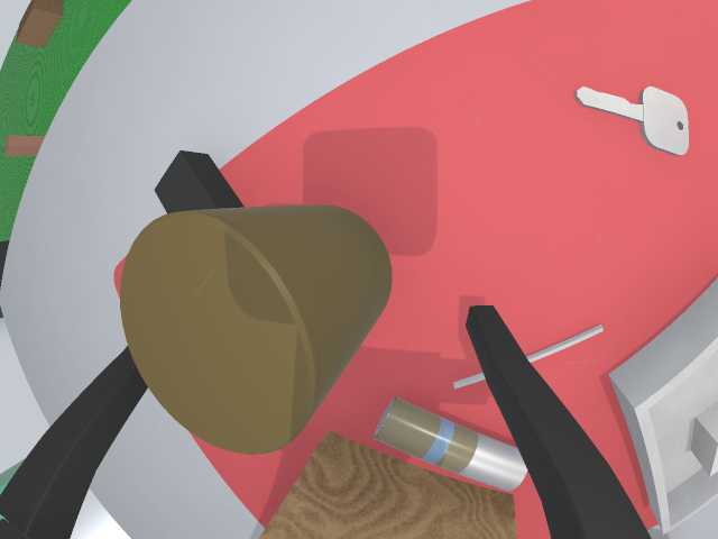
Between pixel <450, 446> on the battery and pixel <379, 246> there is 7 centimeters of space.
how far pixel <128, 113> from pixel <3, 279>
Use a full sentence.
The vector from pixel <128, 113> to pixel <3, 279> has a length of 42 centimeters.

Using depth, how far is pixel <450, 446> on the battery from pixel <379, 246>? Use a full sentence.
The vector from pixel <450, 446> on the battery to pixel <379, 246> has a length of 7 centimeters.

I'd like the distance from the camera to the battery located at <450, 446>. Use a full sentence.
The battery located at <450, 446> is at a depth of 9 centimeters.

